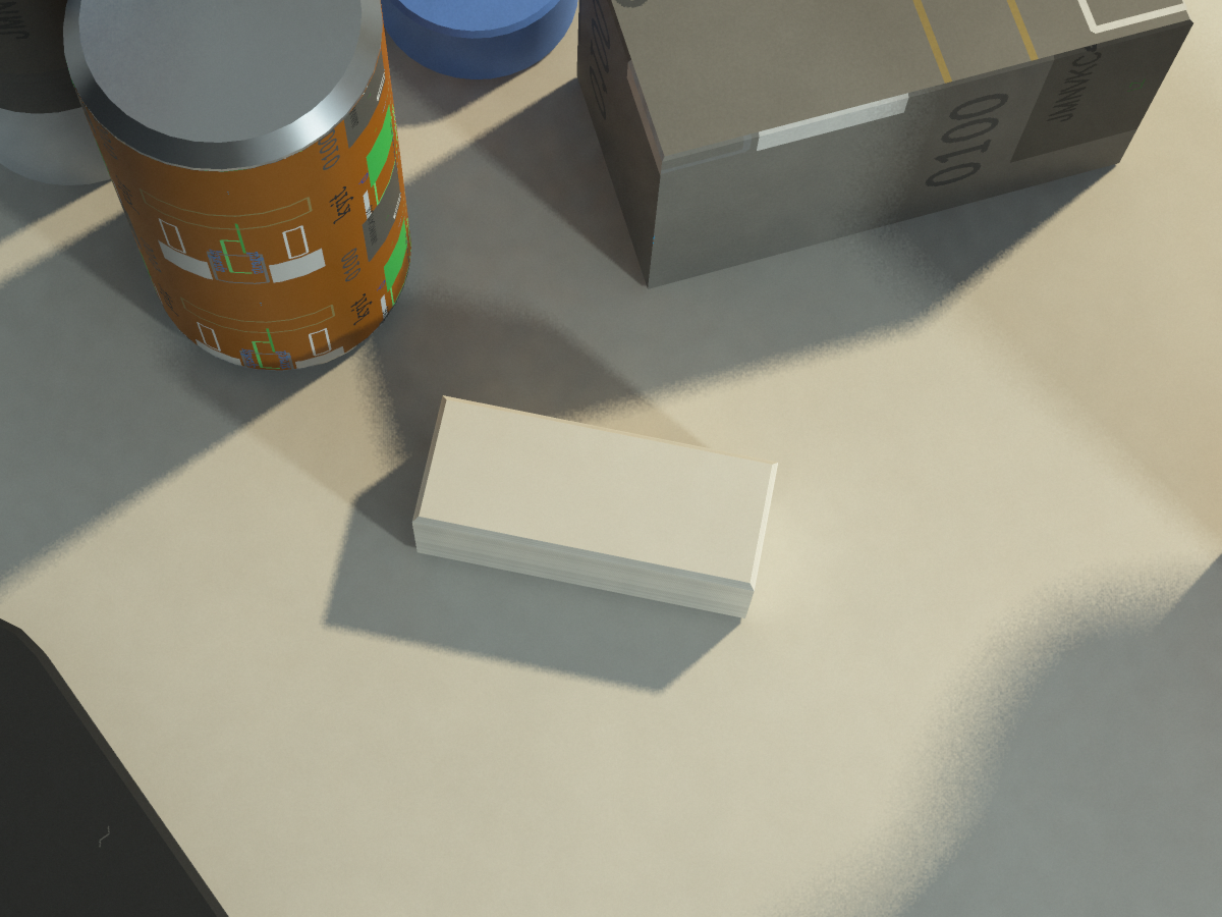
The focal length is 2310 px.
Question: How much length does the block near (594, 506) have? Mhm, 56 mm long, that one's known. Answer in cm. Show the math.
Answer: Actual size ≈ 5.6 cm, as given
No estimate is needed, so the answer is 5.6 cm.
